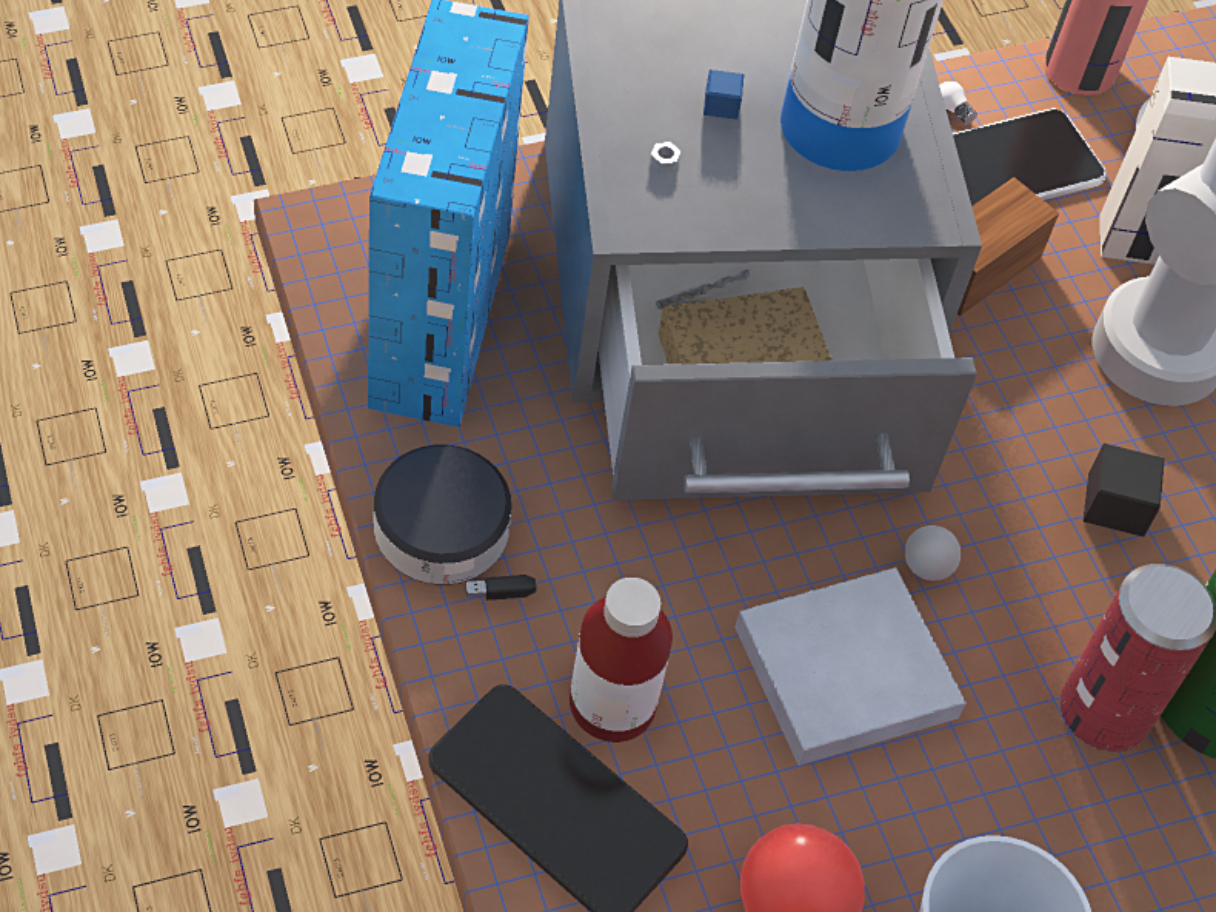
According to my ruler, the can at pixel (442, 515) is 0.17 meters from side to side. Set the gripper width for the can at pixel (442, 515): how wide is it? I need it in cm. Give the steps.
Actual span = 17.0 cm, as given
So the width is 17.0 cm.
